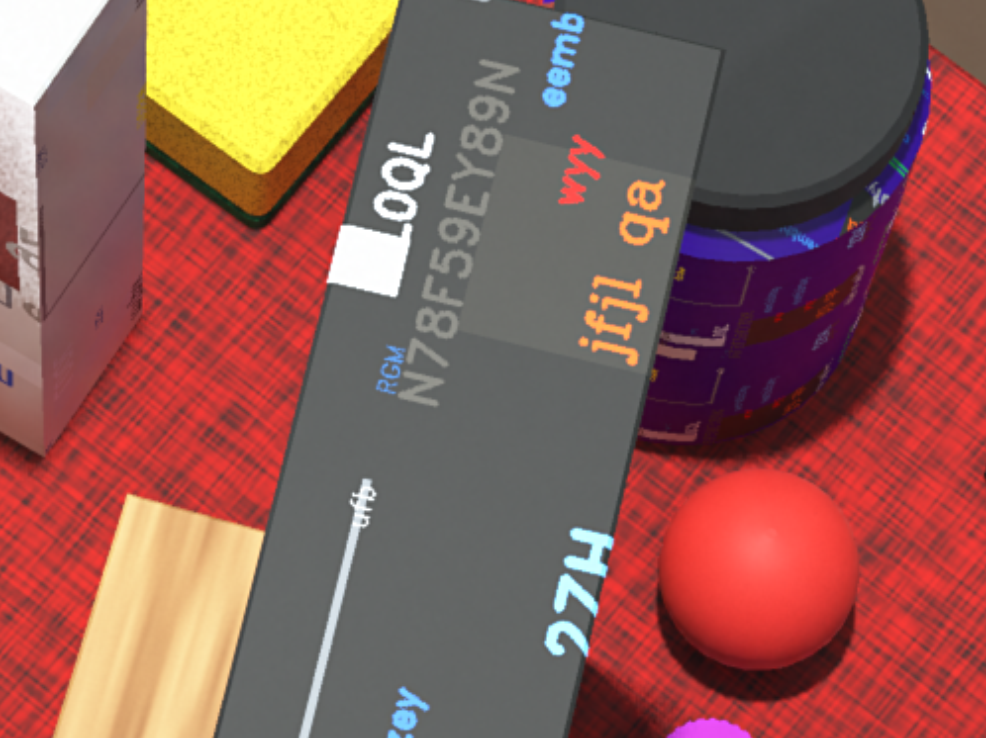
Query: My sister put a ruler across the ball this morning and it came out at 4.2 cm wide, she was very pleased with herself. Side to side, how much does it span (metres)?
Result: 0.042
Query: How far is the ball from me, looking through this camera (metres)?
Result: 1.079
